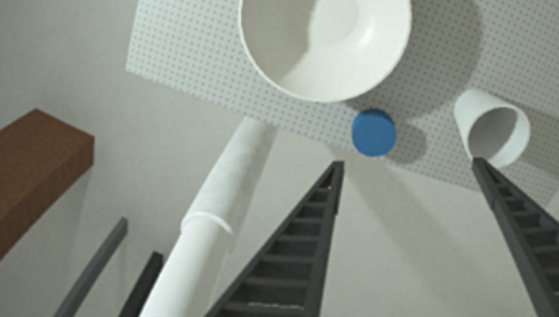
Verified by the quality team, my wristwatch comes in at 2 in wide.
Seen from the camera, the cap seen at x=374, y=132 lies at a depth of 18 in.
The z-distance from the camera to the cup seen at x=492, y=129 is 17 in.
